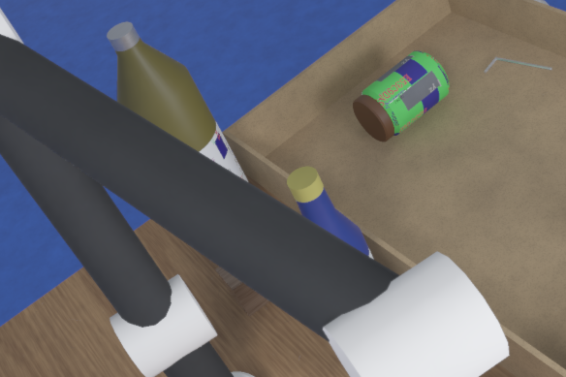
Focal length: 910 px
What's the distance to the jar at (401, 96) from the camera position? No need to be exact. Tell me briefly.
The depth is 114cm.
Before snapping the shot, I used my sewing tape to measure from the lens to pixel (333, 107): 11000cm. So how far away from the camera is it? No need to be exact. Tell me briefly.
Roughly 128cm. The 11000cm figure must have the wrong number or unit.
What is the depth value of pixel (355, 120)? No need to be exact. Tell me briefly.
The depth is 124cm.
